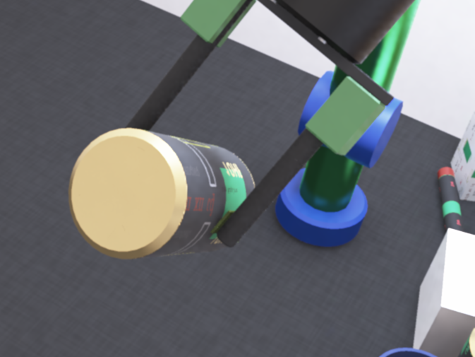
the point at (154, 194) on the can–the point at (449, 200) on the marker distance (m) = 0.641
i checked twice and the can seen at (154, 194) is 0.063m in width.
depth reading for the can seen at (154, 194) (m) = 0.44
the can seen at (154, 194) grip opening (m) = 0.063
